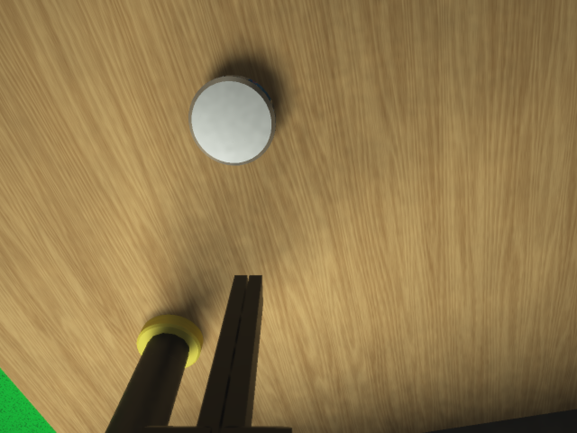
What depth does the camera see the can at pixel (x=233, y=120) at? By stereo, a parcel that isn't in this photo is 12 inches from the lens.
around 12.4 inches
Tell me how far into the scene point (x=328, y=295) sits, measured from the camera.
around 17.8 inches
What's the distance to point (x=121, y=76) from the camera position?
around 12.9 inches
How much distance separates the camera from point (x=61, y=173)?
around 14.5 inches
